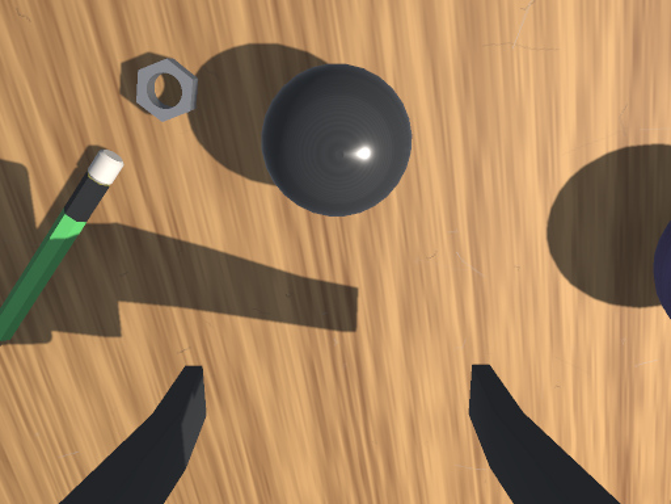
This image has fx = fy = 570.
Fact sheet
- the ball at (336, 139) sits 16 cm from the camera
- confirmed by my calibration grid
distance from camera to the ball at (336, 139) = 16 cm
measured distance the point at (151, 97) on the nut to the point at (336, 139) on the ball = 7 cm
